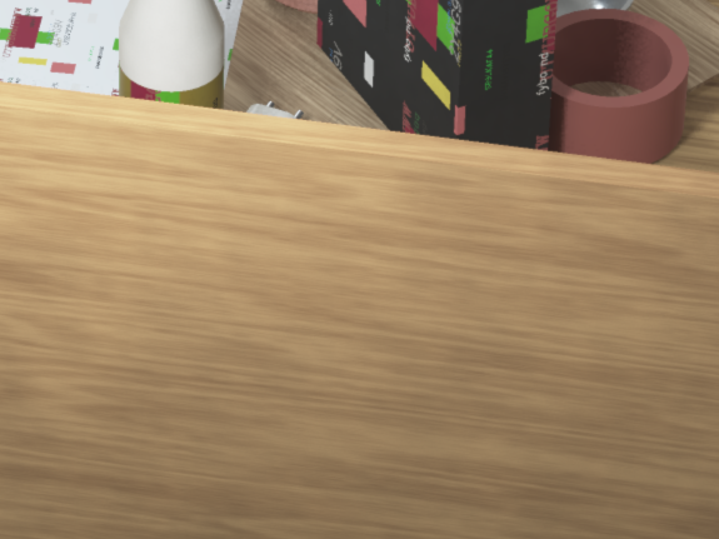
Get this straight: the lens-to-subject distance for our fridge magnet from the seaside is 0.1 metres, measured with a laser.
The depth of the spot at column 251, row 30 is 3.34 metres.
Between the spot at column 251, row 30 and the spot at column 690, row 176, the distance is 0.66 metres.
